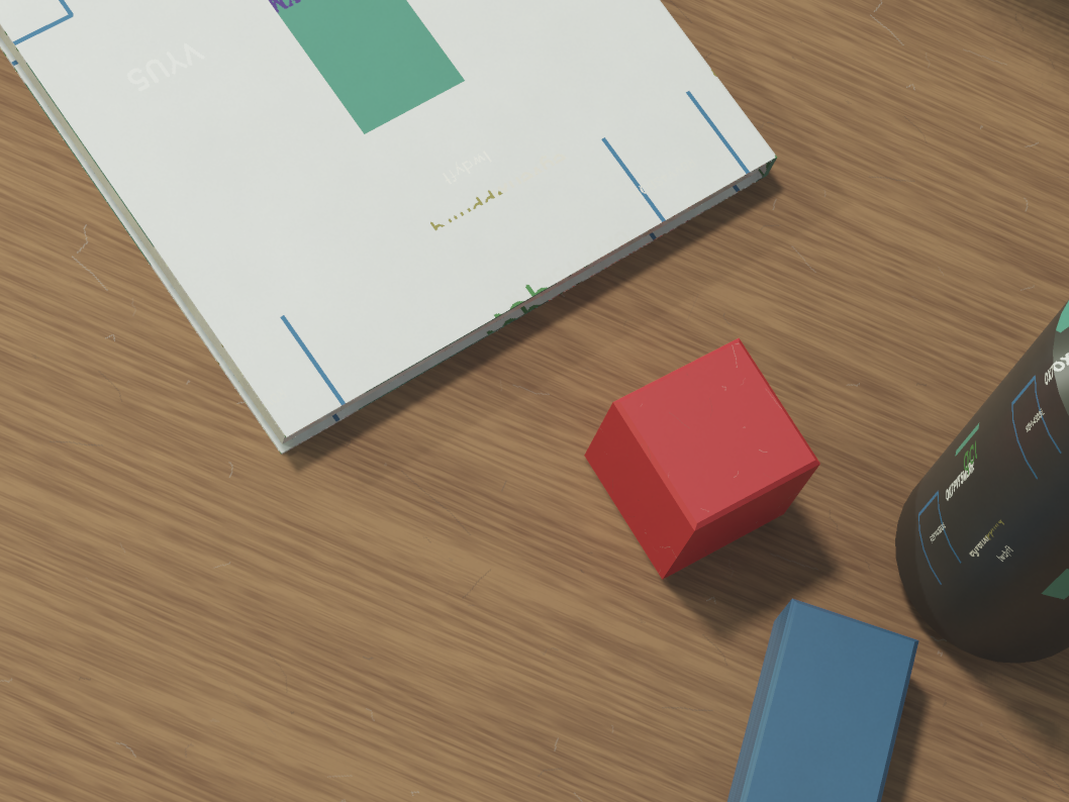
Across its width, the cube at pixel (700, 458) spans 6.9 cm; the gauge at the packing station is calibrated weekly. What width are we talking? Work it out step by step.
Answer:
Physical span = 6.9 cm, as given
So the width is 6.9 cm.
